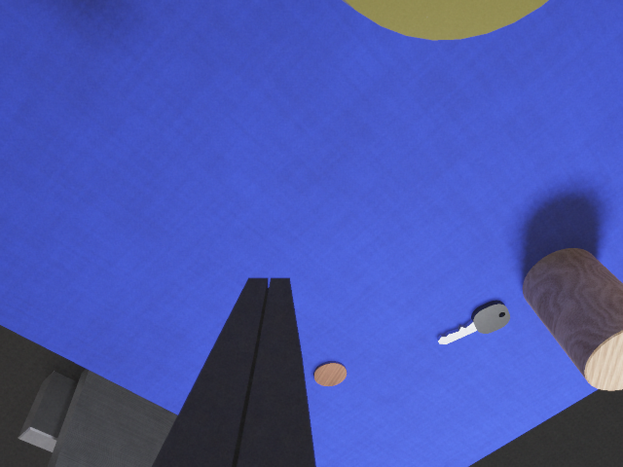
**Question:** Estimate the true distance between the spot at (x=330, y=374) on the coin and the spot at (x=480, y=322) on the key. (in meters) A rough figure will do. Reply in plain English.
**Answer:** From the spot at (x=330, y=374) on the coin to the spot at (x=480, y=322) on the key it is 0.09 m.

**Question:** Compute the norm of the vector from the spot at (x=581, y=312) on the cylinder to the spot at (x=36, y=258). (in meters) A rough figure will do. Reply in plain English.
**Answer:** Taking depth into account, the spot at (x=581, y=312) on the cylinder and the spot at (x=36, y=258) are 0.26 m apart.

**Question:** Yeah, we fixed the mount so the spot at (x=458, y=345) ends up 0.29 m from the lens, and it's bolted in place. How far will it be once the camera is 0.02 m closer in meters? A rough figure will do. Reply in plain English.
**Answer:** Going by the figure you gave, it's 0.27 m.

